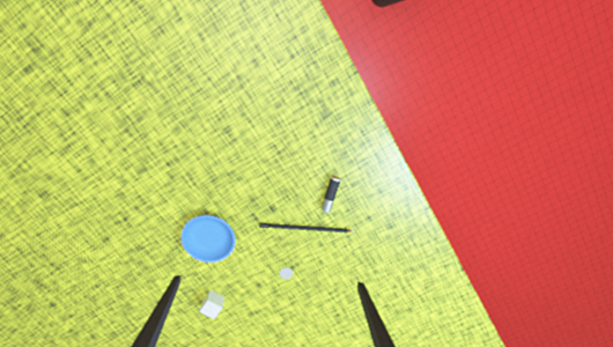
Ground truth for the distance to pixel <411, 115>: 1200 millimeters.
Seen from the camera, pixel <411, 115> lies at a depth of 1200 millimeters.
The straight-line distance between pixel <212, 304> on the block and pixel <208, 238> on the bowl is 91 millimeters.
